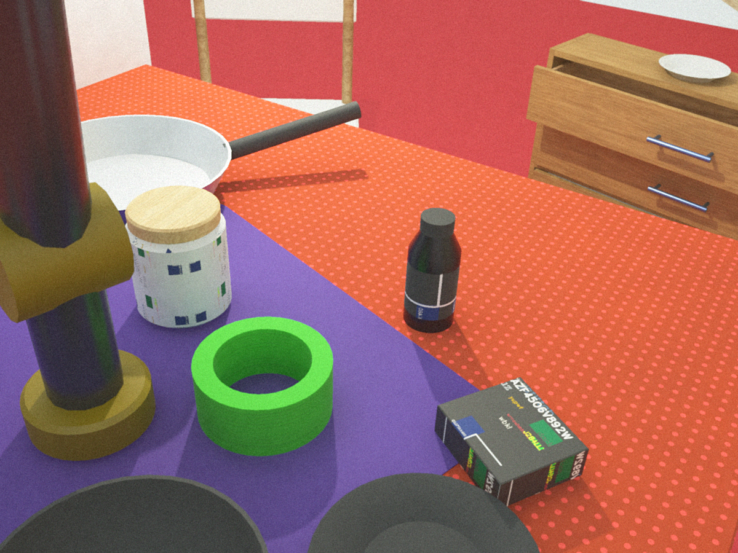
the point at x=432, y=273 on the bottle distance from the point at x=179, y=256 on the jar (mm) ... 215
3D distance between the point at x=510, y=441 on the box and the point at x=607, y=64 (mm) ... 1330
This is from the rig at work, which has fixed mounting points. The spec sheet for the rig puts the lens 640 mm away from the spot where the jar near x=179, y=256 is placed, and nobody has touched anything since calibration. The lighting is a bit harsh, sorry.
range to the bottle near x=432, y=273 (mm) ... 660
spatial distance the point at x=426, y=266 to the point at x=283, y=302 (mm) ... 150
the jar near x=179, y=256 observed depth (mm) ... 640
